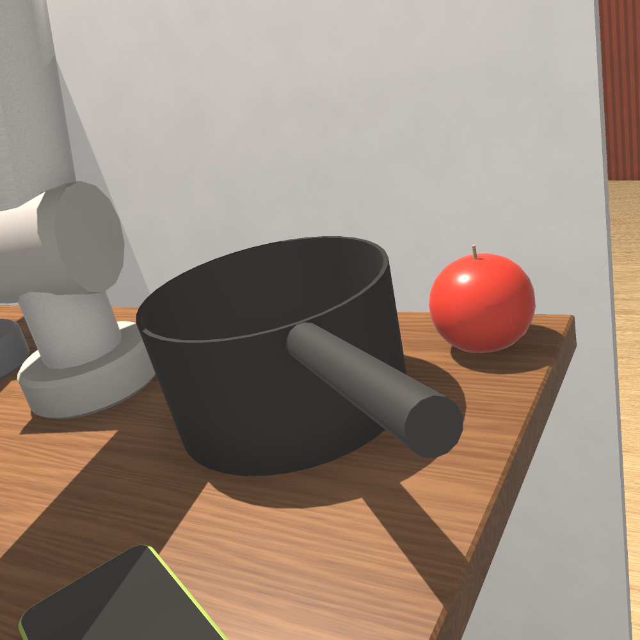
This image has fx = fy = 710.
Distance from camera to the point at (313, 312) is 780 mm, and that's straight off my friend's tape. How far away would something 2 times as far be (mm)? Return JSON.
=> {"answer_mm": 1560}
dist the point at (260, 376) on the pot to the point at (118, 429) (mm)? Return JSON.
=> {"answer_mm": 247}
